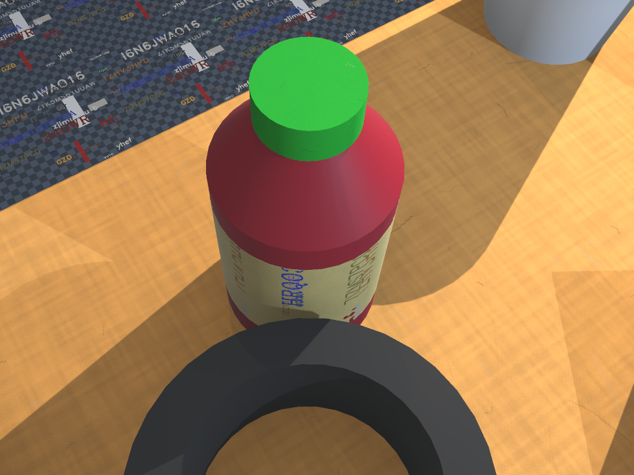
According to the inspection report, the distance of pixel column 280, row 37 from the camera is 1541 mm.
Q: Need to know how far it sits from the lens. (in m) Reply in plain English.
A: It's 1.541 metres.
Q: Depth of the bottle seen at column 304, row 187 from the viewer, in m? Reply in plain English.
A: The depth is 0.212 metres.
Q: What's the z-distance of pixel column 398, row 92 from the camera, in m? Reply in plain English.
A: That's 0.365 metres.
